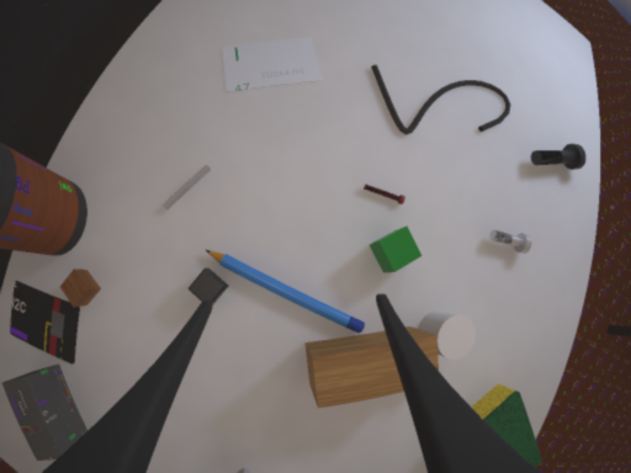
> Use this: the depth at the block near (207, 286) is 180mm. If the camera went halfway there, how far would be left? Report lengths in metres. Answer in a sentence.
It works out to 0.09 metres.
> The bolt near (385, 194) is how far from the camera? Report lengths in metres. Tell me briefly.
Depth: 0.214 metres.
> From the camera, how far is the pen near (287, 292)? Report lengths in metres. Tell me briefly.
0.194 metres.
